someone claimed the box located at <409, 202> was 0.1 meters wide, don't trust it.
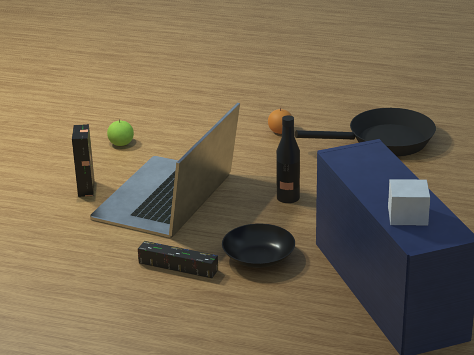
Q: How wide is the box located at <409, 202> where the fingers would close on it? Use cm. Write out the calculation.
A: Depth ≈ 224.8 cm
Endpoints: (388, 202), (429, 202)
Span in pixels = 429 − 388 = 41 px
Focal length ≈ 1110 px
Actual span = depth × span in pixels / focal length = 224.8 × 41 / 1110 = 8.3 cm
